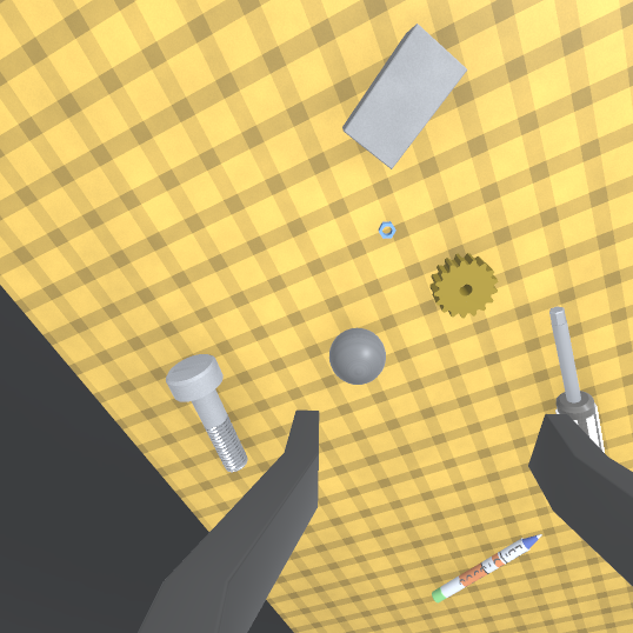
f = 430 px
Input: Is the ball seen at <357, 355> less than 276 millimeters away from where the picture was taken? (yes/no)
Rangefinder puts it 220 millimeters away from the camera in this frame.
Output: Yes
